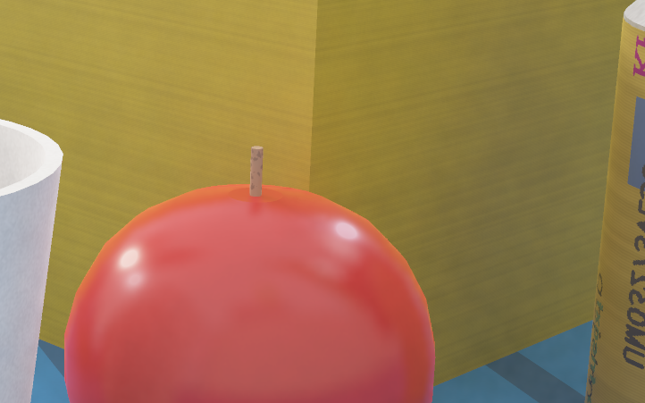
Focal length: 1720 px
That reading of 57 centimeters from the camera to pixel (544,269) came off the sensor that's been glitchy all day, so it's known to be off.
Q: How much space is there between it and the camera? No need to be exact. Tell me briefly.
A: I'd say 49 centimeters.
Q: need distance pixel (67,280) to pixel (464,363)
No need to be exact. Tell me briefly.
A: The distance is about 11 centimeters.
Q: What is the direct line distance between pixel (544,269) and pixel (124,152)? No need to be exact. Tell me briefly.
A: Approximately 13 centimeters.
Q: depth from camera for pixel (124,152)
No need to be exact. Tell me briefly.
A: Roughly 44 centimeters from the viewpoint.
